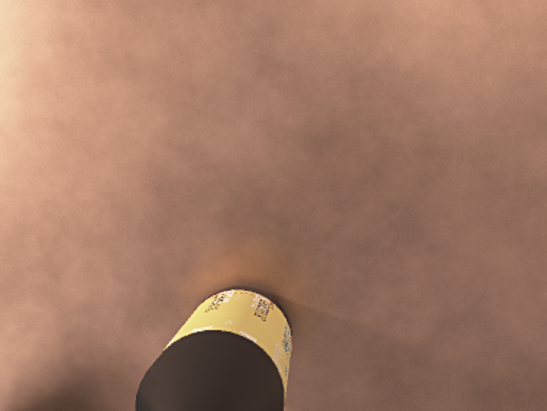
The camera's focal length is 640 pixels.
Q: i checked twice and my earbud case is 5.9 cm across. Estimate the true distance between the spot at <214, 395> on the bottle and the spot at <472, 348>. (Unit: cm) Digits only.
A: 21.9
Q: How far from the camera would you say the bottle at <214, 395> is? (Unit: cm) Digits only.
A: 26.6
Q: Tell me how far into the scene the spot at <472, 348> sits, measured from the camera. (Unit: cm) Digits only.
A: 41.7
